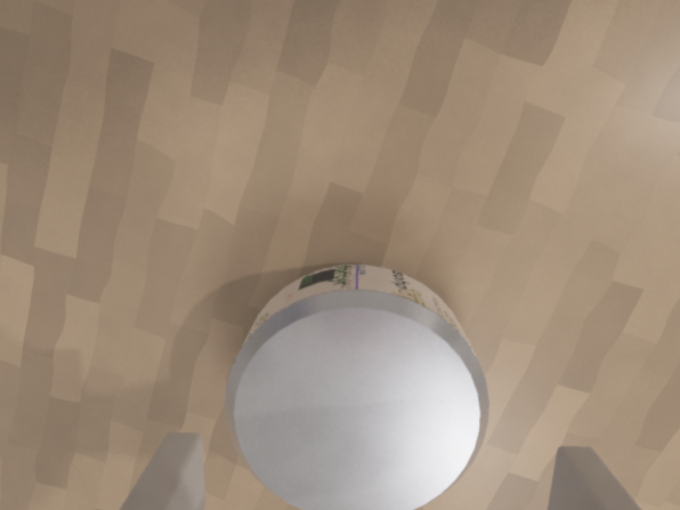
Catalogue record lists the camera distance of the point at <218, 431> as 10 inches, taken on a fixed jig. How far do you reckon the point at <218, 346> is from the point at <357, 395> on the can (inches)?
Around 3.3 inches
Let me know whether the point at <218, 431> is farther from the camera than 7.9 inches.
Yes
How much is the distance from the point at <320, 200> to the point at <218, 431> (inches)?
Around 5.4 inches
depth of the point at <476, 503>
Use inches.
Around 10.3 inches
